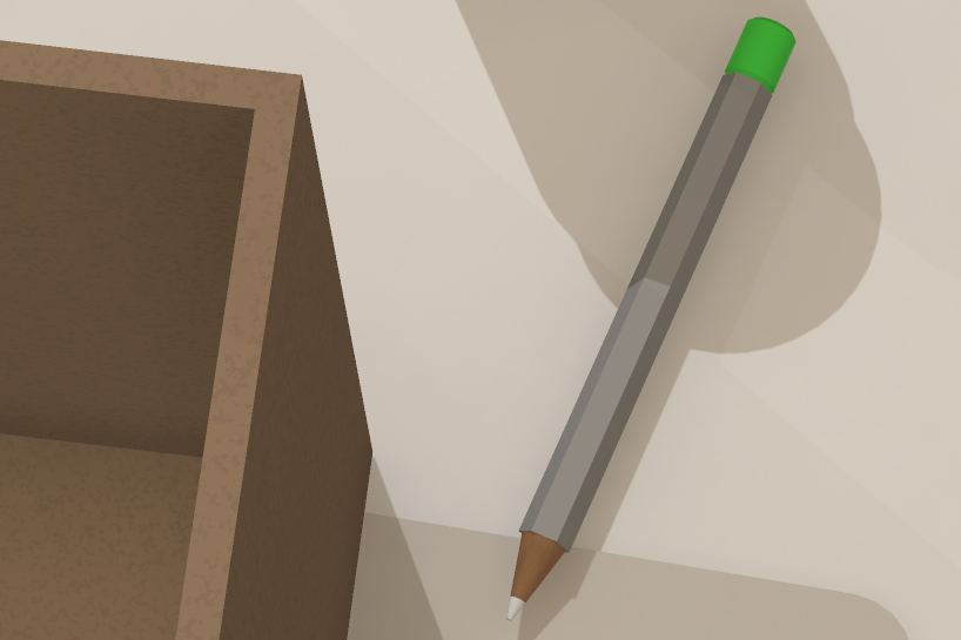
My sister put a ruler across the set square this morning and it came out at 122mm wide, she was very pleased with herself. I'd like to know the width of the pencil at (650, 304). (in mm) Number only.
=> 11
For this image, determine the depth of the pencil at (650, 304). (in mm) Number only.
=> 751
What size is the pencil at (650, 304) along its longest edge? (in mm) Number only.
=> 135
